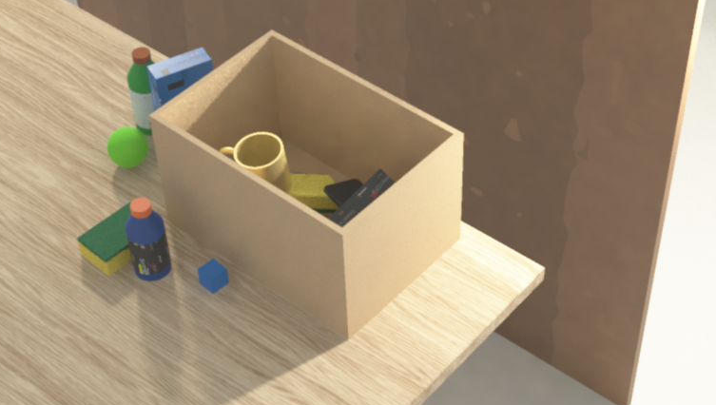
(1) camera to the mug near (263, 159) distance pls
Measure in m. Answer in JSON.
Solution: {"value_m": 2.05}
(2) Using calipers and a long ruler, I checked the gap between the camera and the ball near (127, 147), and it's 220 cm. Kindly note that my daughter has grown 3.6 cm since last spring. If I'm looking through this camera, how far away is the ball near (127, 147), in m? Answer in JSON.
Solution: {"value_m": 2.2}
